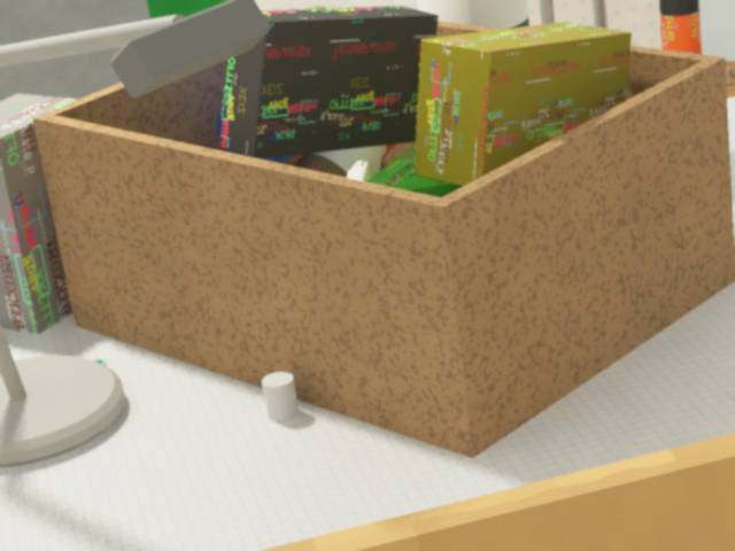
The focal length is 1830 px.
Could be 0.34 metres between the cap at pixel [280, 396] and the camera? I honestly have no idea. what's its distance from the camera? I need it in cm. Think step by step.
Actual span ≈ 3.1 cm
Endpoints: (276, 373), (284, 420)
Apparent span = √((284 - 276)² + (420 - 373)²) = 48 px
Distance = focal length · actual span / apparent span = 1830 · 3.1 / 48 = 118.2 cm
